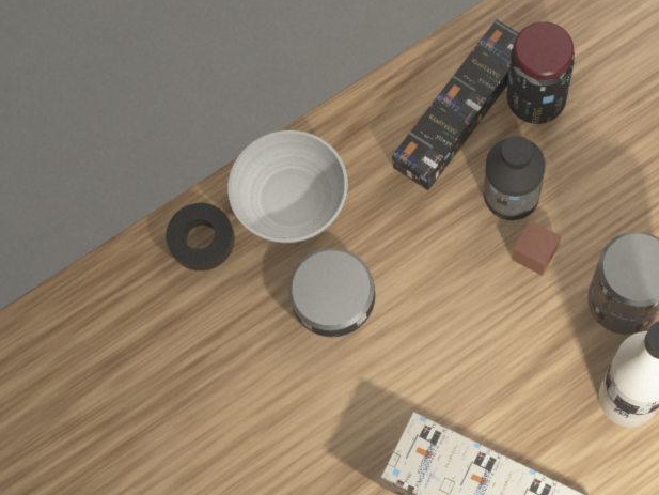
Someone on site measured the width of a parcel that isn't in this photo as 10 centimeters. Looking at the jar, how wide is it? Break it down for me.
Distance from the camera ≈ 133.7 cm
Endpoints: (510, 69), (571, 75)
Apparent span = √((571 − 510)² + (75 − 69)²) = 61 px
Focal length ≈ 1350 px
Physical span = distance from the camera × apparent span ÷ focal length = 133.7 × 61 ÷ 1350 = 6.0 cm
